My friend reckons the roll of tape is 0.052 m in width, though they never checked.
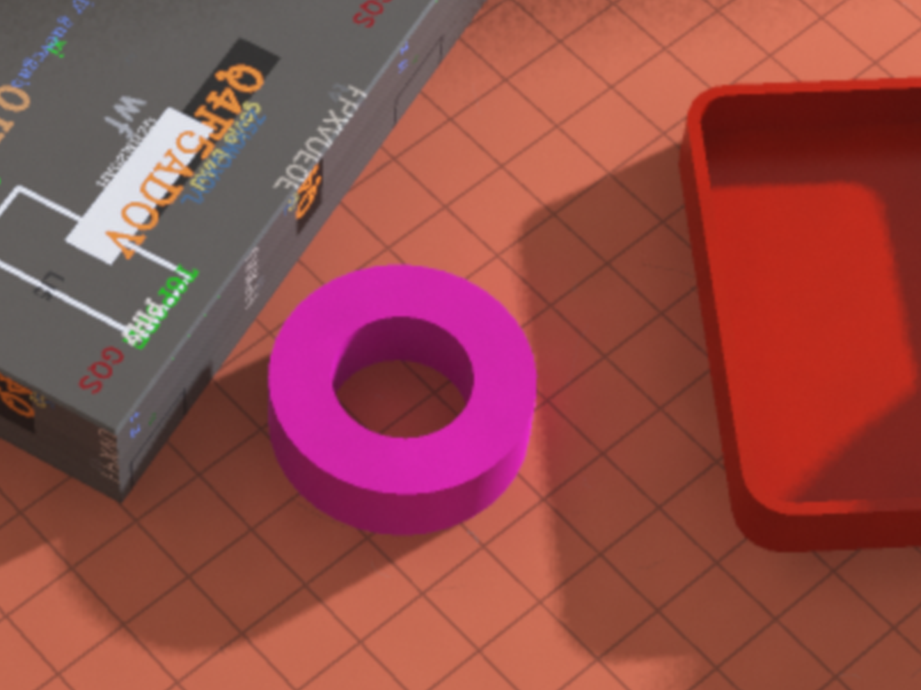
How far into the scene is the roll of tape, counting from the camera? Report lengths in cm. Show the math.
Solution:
Actual size ≈ 5.9 cm
Edges: (269, 400), (534, 400)
Size in pixels = 534 - 269 = 265 px
Focal length ≈ 3050 px
Depth = focal length · actual size / size in pixels = 3050 · 5.9 / 265 = 67.9 cm
